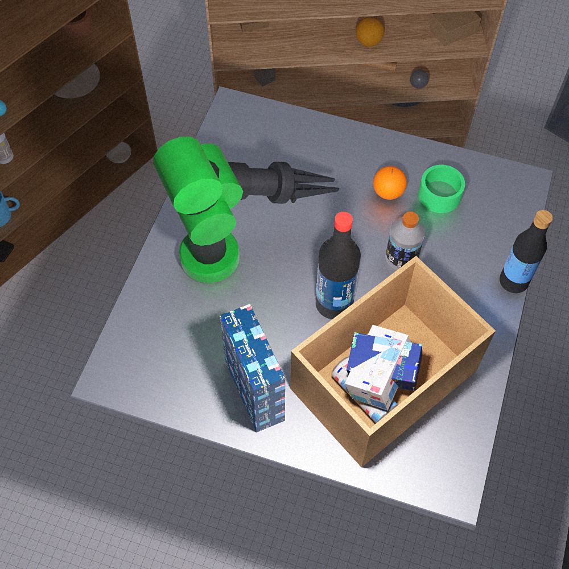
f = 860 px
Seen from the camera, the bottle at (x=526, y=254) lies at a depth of 1.62m.
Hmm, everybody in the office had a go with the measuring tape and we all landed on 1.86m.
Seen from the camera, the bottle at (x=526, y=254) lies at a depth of 1.86m.
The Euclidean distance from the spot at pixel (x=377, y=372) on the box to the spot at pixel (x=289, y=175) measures 0.48m.
